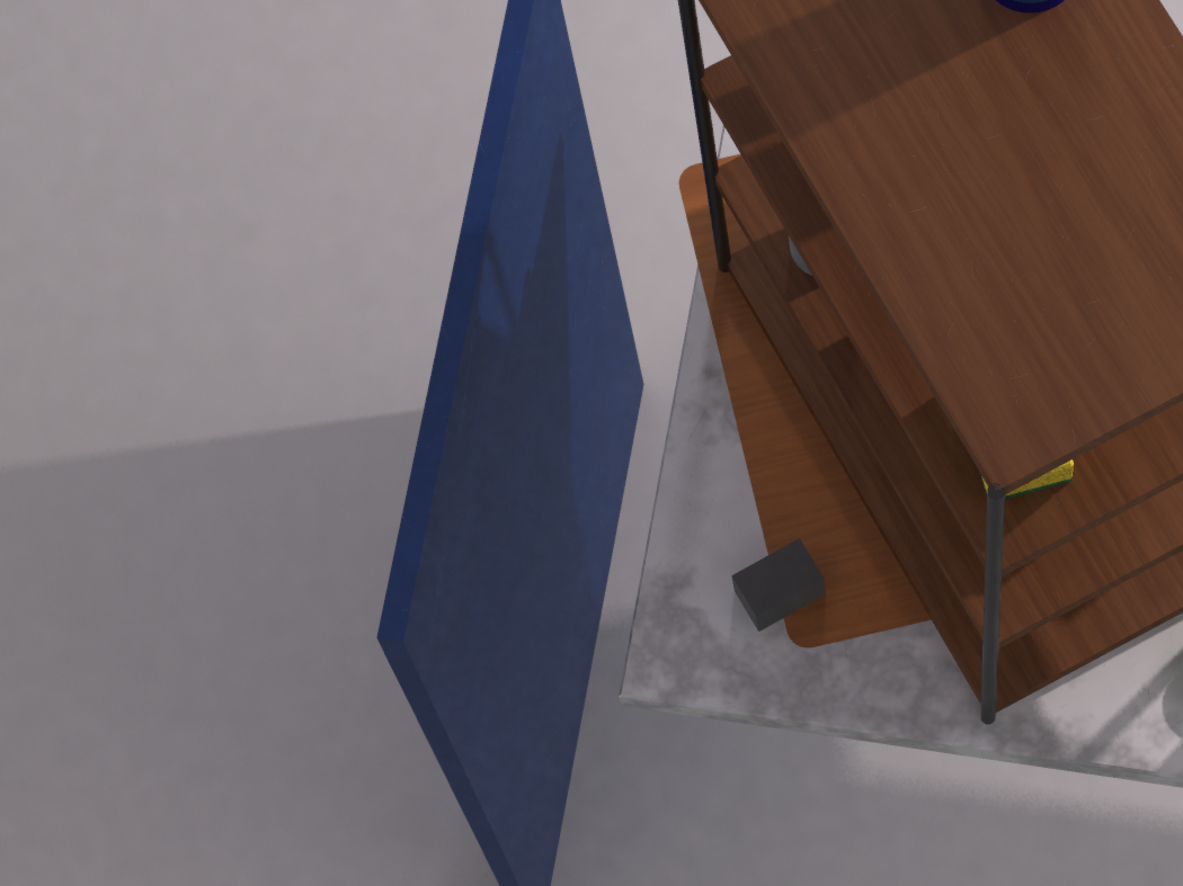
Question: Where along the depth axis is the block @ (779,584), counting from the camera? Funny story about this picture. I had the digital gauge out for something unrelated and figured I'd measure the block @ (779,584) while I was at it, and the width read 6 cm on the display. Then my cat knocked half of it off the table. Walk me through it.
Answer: Actual span ≈ 6.0 cm (given)
Endpoints: (742, 605), (815, 564)
Span in pixels = sqrt((815 - 742)^2 + (605 - 564)^2) = 84 px
Focal length ≈ 3790 px
Depth = focal length * actual span / span in pixels = 3790 * 6.0 / 84 = 270.7 cm
